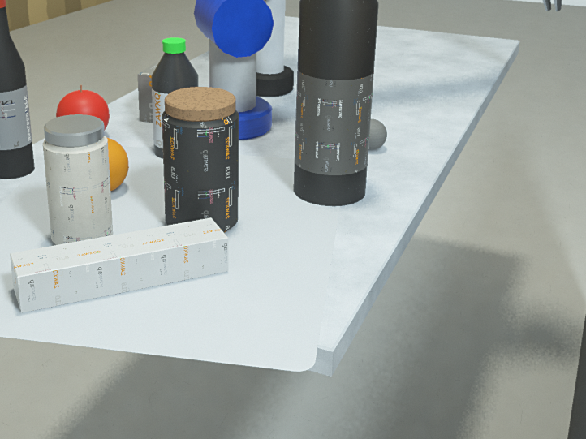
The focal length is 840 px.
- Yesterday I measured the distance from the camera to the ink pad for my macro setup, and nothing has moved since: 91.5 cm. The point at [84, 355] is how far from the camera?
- 174.4 cm
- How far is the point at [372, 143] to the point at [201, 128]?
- 35 cm
